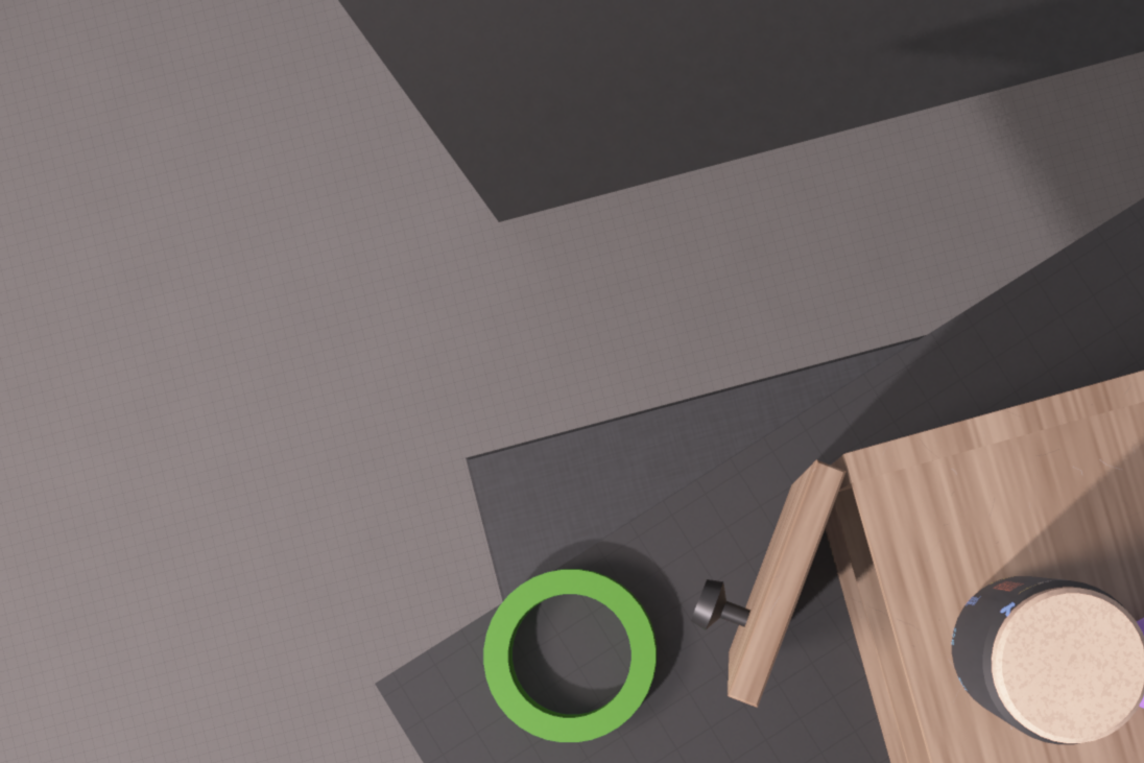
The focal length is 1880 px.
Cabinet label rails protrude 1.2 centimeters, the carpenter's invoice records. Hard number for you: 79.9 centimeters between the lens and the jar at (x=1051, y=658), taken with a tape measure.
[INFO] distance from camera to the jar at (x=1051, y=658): 79.9 centimeters.
